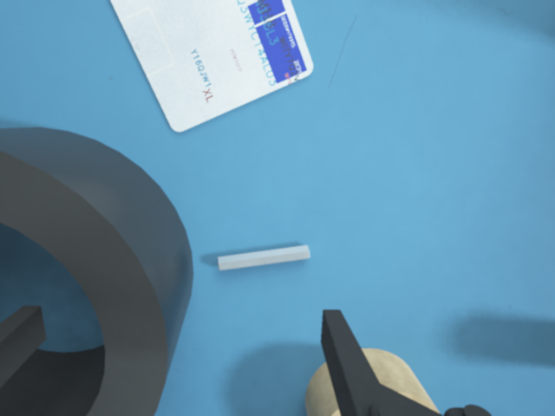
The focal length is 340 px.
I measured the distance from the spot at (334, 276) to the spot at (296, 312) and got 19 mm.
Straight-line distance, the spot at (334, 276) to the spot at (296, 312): 19 mm.
